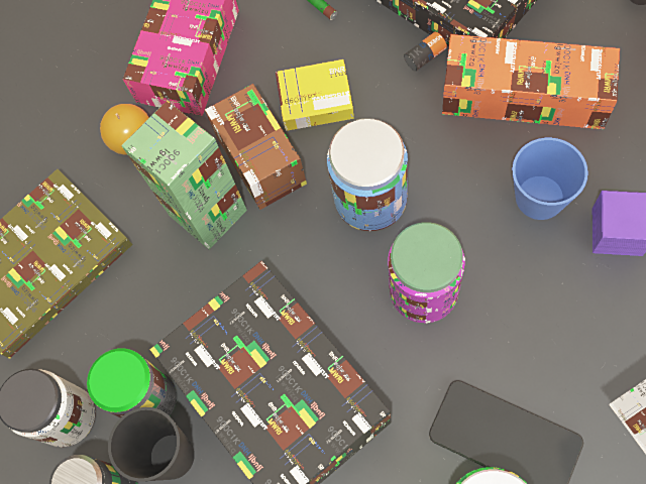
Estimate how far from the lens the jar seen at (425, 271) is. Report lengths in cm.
90.2 centimeters
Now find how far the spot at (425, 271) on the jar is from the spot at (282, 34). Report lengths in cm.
43.3 centimeters
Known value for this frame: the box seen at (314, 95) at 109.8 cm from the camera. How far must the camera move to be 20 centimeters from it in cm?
89.8 centimeters
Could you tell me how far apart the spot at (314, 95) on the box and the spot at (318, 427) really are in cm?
42 centimeters
